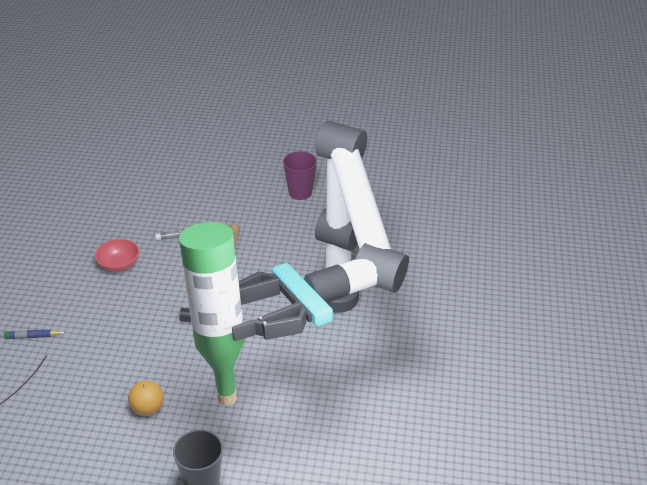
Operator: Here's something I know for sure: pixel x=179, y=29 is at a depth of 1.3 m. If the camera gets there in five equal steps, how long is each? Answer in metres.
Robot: 0.26
